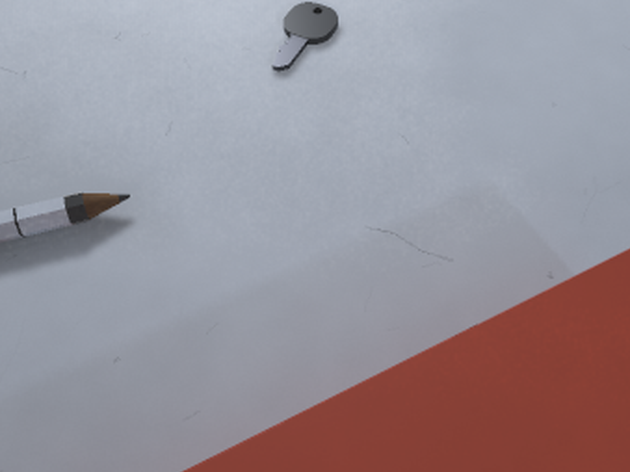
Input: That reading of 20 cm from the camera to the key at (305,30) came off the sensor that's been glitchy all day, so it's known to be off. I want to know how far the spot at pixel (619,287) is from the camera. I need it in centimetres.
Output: 22.9
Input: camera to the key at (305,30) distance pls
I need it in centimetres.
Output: 34.5
